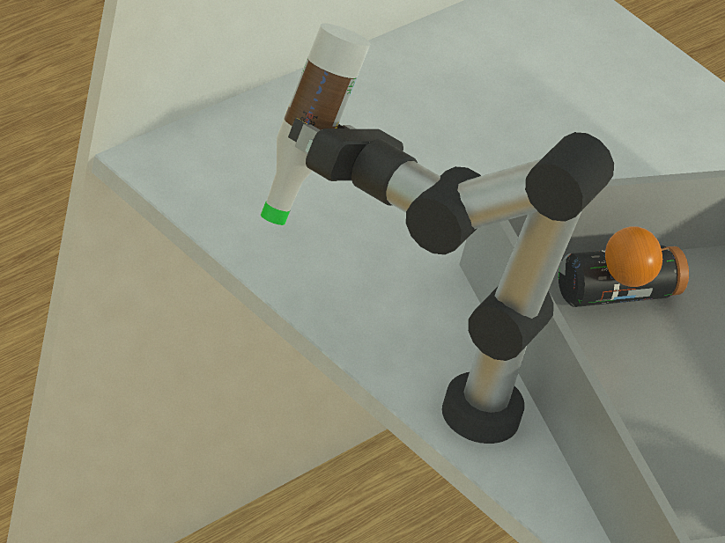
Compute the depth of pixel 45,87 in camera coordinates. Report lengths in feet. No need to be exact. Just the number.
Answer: 18
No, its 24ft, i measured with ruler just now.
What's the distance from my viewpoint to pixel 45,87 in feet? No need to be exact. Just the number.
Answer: 24
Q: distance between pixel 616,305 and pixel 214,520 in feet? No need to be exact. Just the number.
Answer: 5
